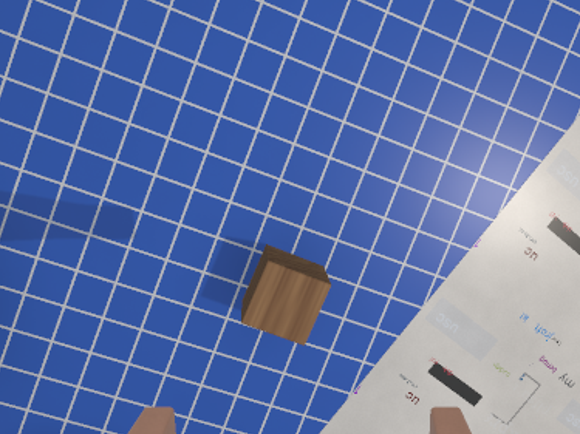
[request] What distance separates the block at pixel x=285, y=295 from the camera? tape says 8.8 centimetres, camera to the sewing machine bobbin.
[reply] Depth: 27 centimetres.
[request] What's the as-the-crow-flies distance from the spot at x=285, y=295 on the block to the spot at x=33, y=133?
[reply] About 13.7 centimetres.
